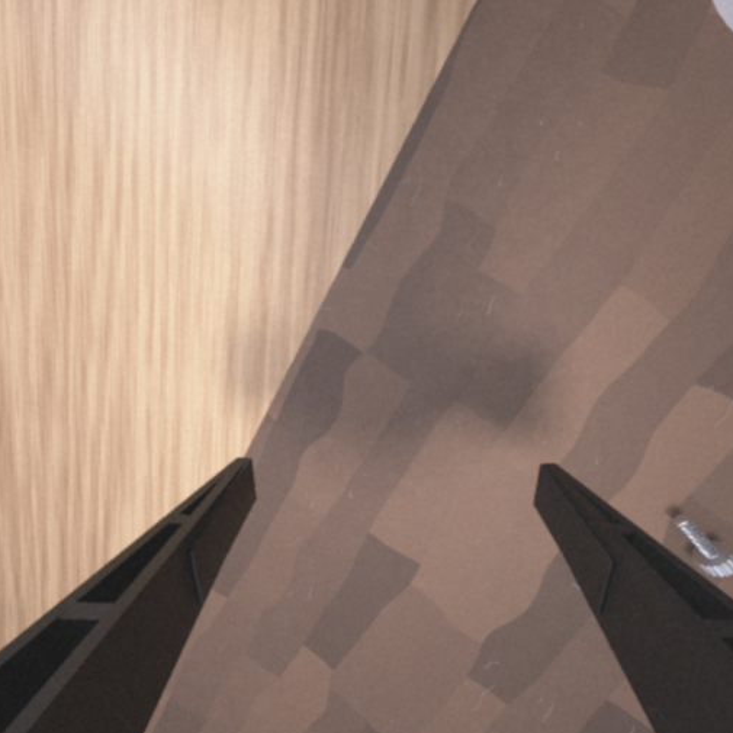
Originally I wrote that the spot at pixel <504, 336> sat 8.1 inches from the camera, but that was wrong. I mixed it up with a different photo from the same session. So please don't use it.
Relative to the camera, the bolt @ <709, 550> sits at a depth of 5.6 inches.
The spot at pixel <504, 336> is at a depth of 6.4 inches.
